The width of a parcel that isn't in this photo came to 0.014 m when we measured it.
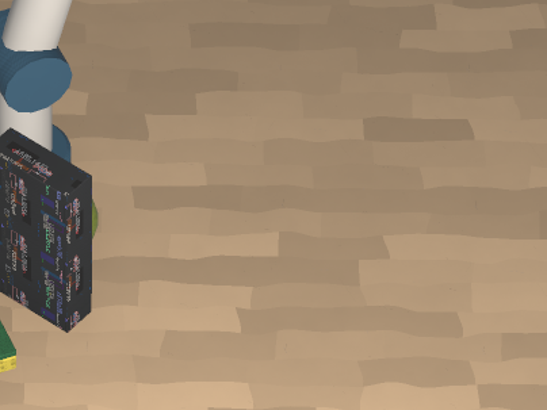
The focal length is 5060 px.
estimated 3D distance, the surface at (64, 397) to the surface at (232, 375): 0.16 m
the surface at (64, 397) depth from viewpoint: 4.63 m
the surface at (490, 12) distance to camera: 4.99 m
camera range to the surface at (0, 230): 4.65 m
